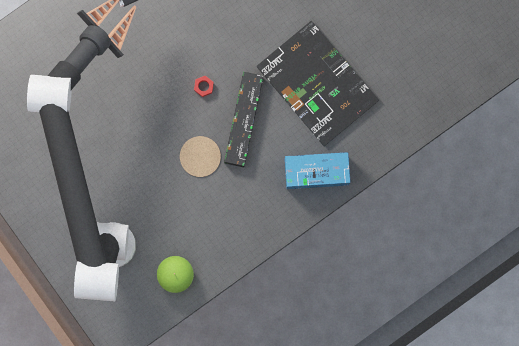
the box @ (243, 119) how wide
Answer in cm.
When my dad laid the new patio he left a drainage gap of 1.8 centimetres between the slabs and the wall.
4 centimetres

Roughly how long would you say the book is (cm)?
22 centimetres

